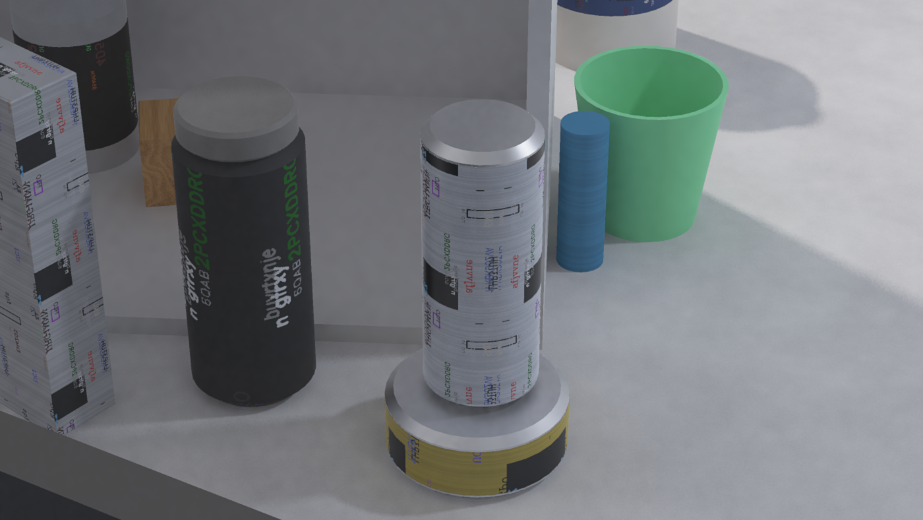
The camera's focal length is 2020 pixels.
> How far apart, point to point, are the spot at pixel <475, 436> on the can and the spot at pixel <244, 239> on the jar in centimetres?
13.6 cm
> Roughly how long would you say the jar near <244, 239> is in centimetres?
15.8 cm
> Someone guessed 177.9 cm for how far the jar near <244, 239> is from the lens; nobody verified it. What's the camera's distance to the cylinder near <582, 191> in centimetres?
104 cm
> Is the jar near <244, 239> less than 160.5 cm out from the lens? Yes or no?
yes
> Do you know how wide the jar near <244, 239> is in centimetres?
5.9 cm
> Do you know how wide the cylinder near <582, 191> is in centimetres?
2.4 cm
